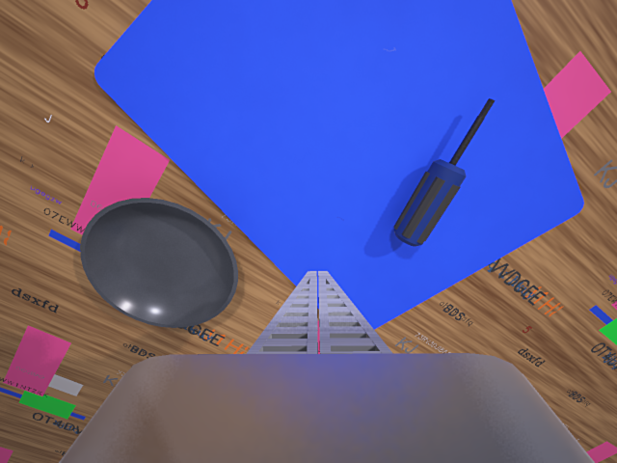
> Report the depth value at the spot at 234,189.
0.192 metres
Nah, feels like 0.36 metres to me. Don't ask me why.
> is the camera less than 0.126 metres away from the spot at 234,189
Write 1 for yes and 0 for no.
0
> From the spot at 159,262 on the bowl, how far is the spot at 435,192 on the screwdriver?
0.2 metres
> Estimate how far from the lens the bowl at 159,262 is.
0.214 metres
